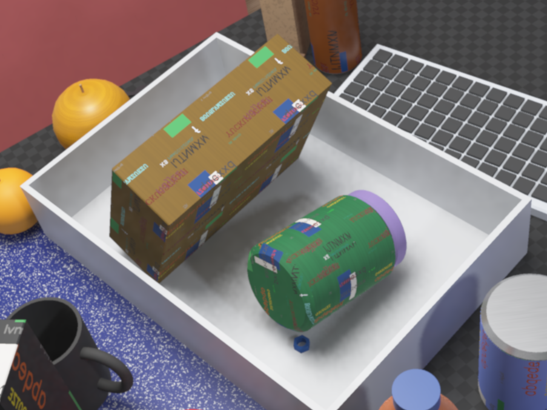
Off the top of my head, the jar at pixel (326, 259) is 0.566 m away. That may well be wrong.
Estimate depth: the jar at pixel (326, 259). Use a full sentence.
Seen from the camera, the jar at pixel (326, 259) lies at a depth of 0.769 m.
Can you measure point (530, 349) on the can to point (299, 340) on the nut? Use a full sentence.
The vector from point (530, 349) on the can to point (299, 340) on the nut has a length of 0.22 m.
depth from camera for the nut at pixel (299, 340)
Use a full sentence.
The nut at pixel (299, 340) has a depth from the camera of 0.826 m.
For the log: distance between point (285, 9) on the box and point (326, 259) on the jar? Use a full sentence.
The direct distance between point (285, 9) on the box and point (326, 259) on the jar works out to 0.34 m.
